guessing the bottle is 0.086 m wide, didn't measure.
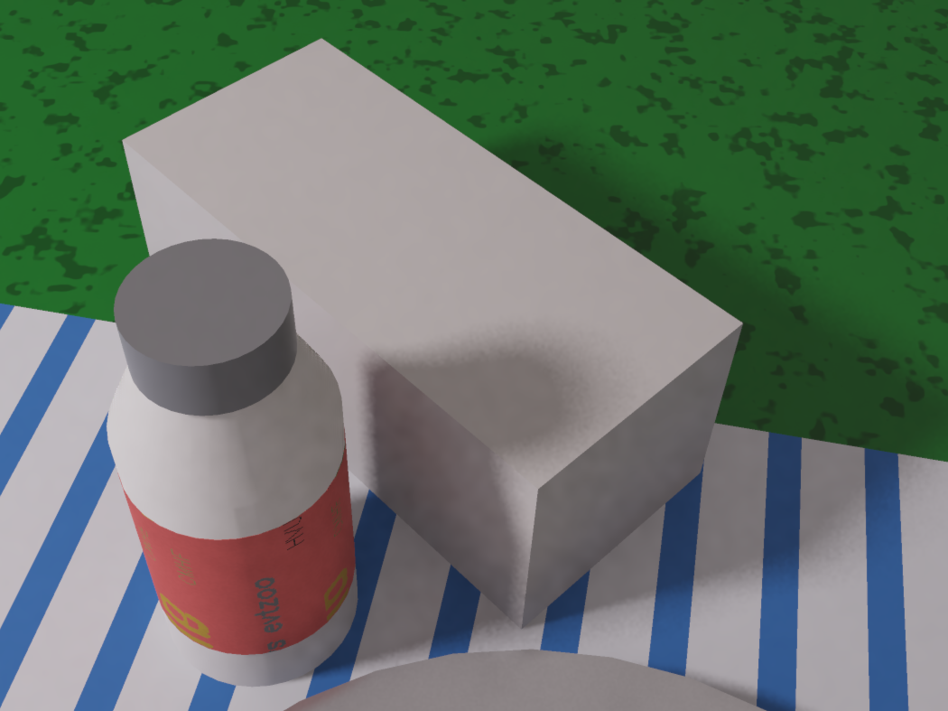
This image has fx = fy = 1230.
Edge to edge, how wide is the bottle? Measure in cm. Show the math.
Depth ≈ 22.8 cm
Opposite edges: (124, 495), (344, 428)
Apparent size = √((344 - 124)² + (495 - 428)²) = 230 px
Physical size = depth · apparent size / focal length = 22.8 · 230 / 1230 = 4.3 cm
